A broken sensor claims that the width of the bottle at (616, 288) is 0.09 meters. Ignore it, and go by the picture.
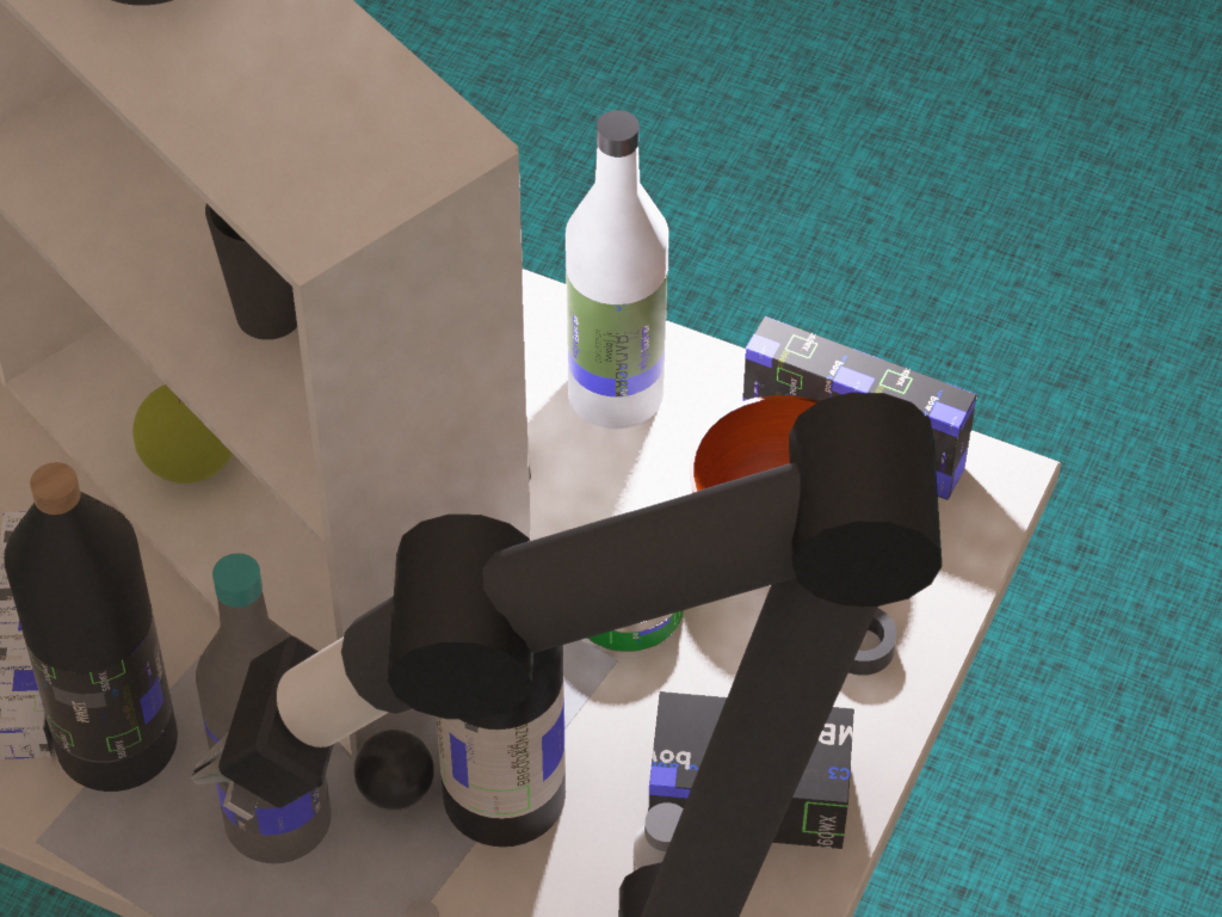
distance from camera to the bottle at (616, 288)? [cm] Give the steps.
True size: about 7.4 cm
Endpoints: (566, 269), (666, 269)
Size in the image = 666 - 566 = 100 px
Focal length: about 2970 px
Depth = focal length * true size / size in the image = 2970 * 7.4 / 100 = 219.8 cm
